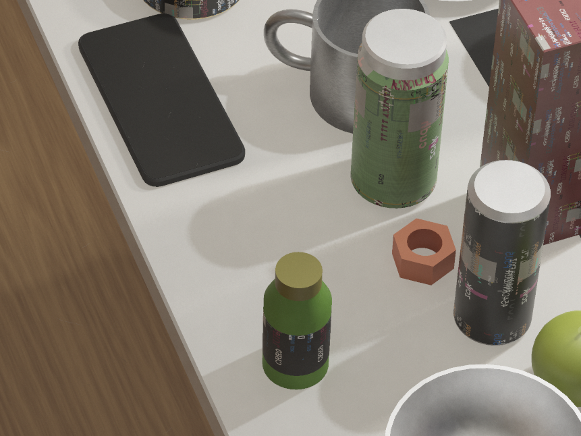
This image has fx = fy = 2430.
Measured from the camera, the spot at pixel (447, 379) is 1.6 meters away.
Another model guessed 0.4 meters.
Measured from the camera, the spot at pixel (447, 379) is 1.6 meters away.
